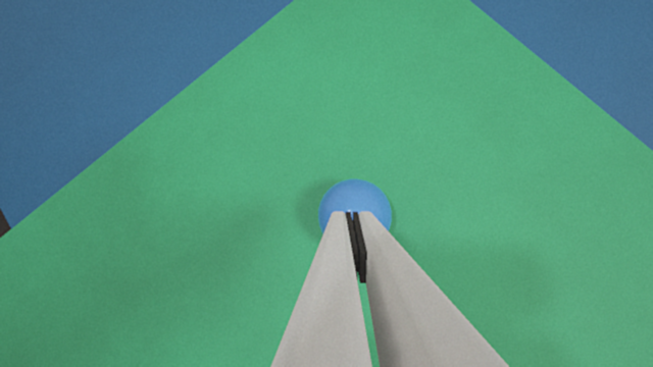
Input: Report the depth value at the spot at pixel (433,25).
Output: 27.2 centimeters.
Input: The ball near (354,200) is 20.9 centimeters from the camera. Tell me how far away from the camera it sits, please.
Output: 20.9 centimeters.
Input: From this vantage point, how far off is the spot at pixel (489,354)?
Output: 5.9 centimeters.
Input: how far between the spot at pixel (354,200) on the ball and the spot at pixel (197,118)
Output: 15.6 centimeters.
